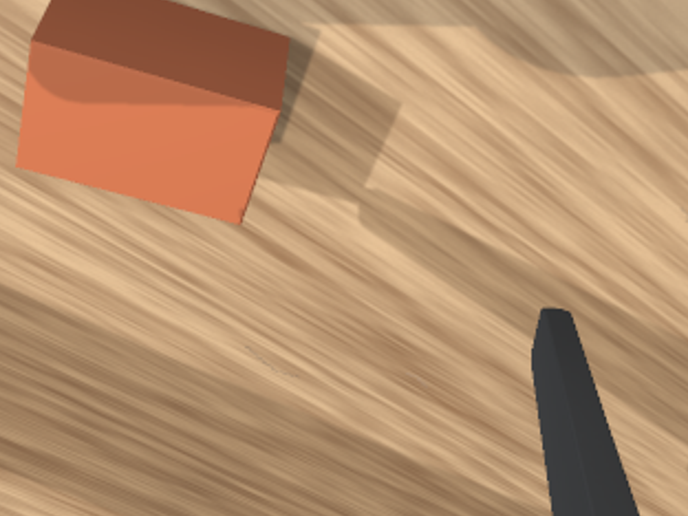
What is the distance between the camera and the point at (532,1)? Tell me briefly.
0.176 meters, roughly.
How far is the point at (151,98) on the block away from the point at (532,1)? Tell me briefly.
roughly 0.073 meters
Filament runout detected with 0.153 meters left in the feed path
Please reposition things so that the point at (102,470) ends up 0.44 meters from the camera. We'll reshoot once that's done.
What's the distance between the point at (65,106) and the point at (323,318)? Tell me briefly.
Around 0.096 meters.
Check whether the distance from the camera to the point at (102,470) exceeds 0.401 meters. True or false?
False
